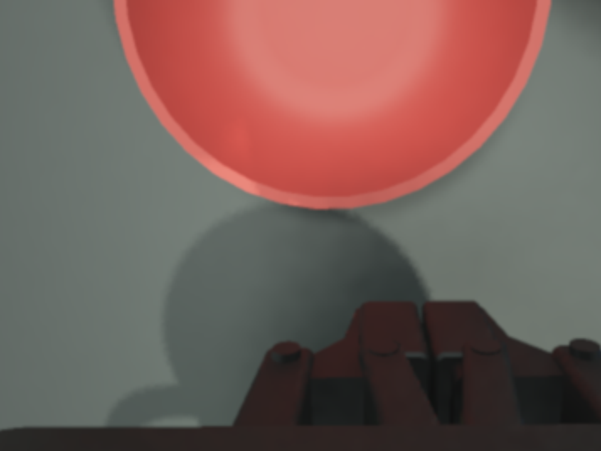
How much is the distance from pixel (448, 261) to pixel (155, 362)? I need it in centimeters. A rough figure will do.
roughly 10 centimeters
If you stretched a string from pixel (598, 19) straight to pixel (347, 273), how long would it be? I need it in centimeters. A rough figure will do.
roughly 10 centimeters
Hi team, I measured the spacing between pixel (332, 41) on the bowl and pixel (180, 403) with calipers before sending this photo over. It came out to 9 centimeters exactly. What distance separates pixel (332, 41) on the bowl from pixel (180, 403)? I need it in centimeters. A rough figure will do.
9 centimeters
